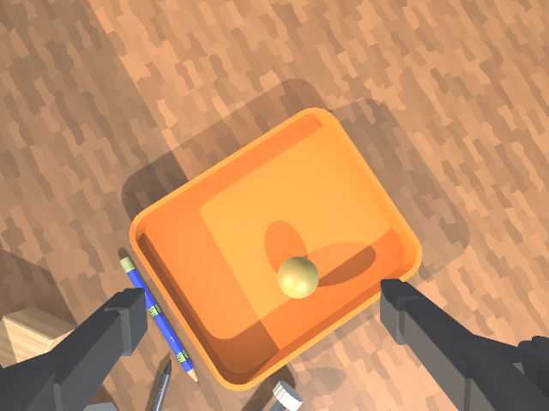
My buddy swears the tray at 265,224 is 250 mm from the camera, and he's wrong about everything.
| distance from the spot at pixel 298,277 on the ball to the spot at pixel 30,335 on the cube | 235 mm |
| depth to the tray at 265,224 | 386 mm |
